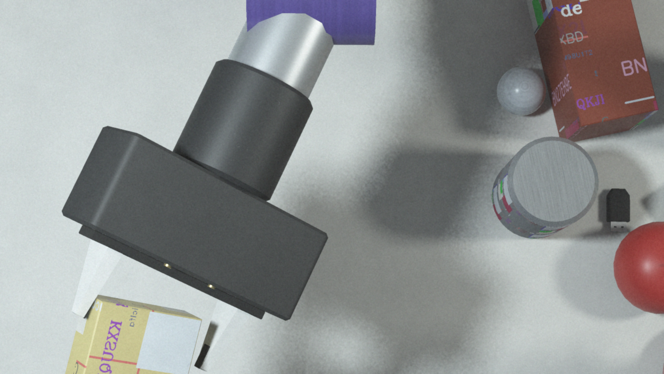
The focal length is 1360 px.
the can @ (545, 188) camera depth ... 43 inches
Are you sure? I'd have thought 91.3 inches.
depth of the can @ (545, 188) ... 43 inches
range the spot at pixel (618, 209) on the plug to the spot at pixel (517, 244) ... 3.7 inches
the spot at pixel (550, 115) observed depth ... 47.8 inches
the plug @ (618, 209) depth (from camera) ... 46.9 inches
